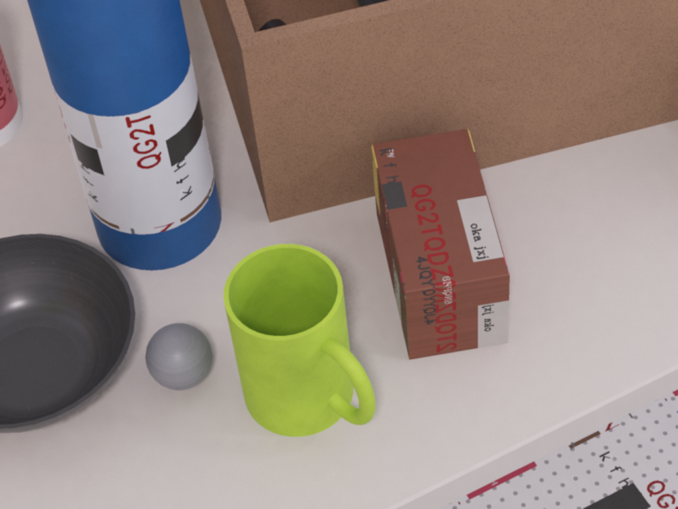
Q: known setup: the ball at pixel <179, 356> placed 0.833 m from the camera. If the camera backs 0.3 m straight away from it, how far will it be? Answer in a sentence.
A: That comes to 1.133 m.
